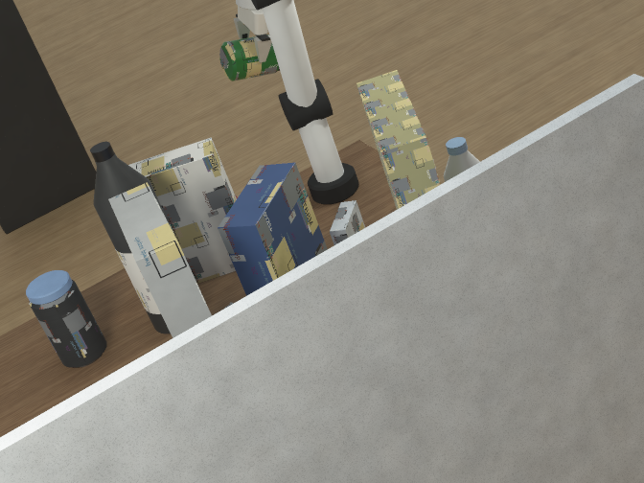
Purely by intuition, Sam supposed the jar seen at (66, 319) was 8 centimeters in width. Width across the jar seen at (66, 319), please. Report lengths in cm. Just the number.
7

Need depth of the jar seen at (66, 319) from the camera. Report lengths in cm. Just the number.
177

